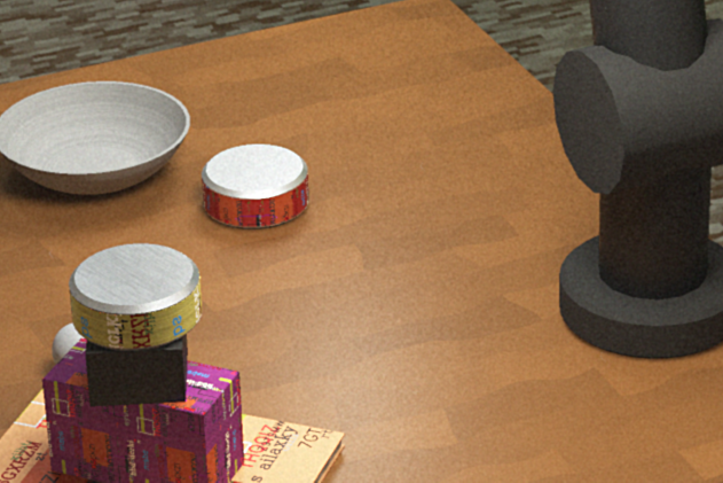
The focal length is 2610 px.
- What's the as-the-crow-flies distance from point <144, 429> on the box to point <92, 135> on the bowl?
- Somewhere around 0.52 meters.
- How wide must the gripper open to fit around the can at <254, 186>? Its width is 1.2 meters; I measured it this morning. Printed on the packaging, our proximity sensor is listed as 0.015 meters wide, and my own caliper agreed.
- It looks closer to 0.08 meters, so I'd double-check that 1.2 meters.
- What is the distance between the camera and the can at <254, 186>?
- Roughly 2.07 meters from the viewpoint.
